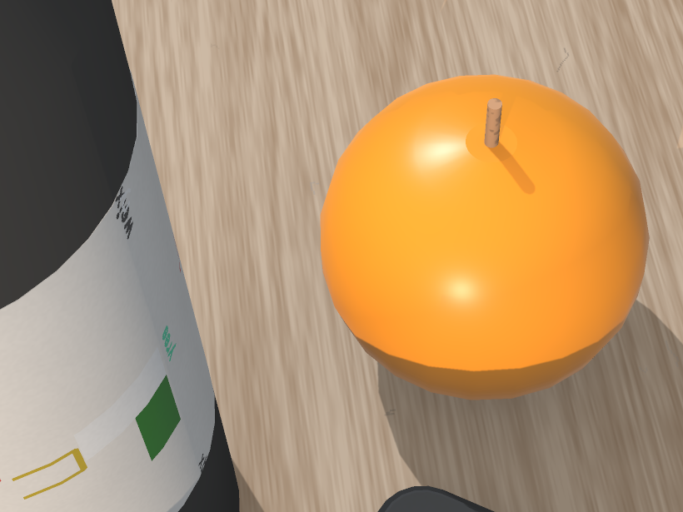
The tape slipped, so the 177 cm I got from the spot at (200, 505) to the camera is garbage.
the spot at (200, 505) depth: 21.7 cm
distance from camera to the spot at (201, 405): 20.5 cm
